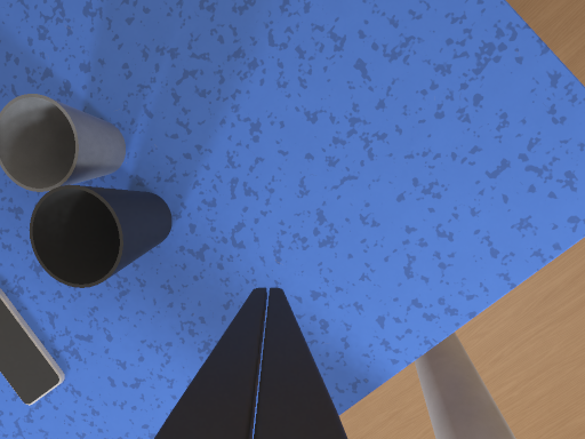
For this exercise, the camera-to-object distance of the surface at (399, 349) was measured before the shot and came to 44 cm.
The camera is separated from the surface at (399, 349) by 44 cm.
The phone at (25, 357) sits 51.8 cm from the camera.
